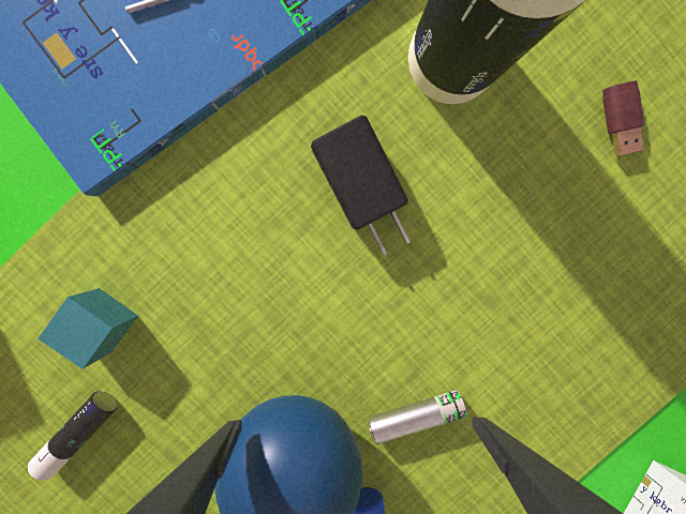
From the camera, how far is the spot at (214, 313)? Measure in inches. I'd say 8.2 in.
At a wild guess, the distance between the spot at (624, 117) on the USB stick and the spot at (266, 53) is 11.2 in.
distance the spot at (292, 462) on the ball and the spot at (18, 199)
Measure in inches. About 7.5 in apart.
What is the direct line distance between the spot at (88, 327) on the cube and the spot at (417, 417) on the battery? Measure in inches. Straight line: 6.5 in.
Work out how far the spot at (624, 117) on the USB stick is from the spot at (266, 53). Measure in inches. Approximately 7 in.
